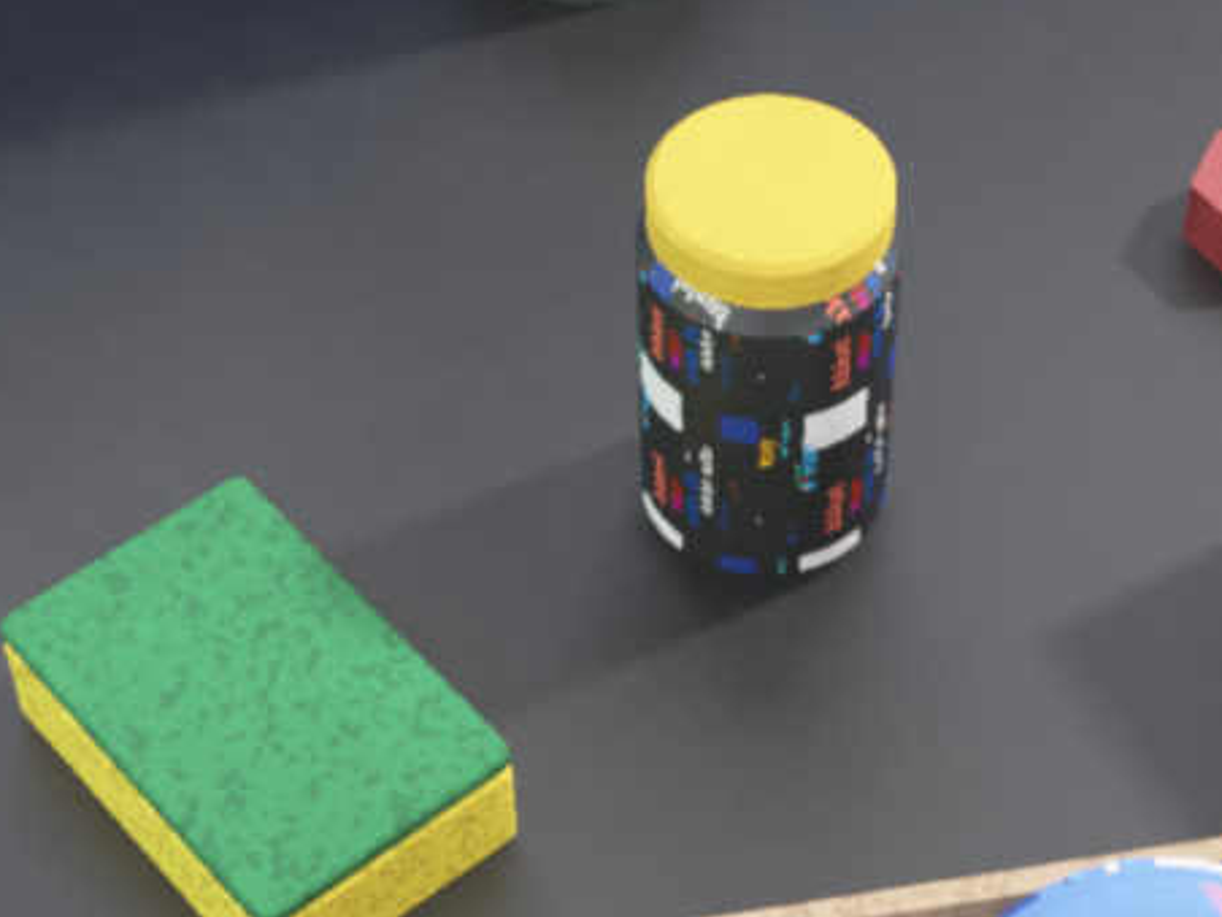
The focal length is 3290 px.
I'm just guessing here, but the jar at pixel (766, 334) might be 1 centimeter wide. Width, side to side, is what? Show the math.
Depth ≈ 77.2 cm
Edge pixels: (639, 335), (896, 335)
Size in the image = 896 - 639 = 257 px
Physical size = depth · size in the image / focal length = 77.2 · 257 / 3290 = 6.0 cm
